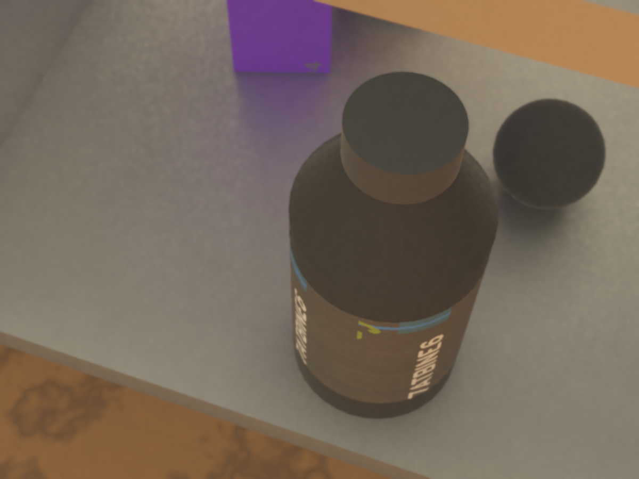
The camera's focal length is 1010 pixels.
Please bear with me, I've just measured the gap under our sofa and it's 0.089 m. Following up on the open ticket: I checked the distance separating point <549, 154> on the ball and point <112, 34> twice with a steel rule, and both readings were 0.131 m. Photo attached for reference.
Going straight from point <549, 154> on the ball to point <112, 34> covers 0.131 m.
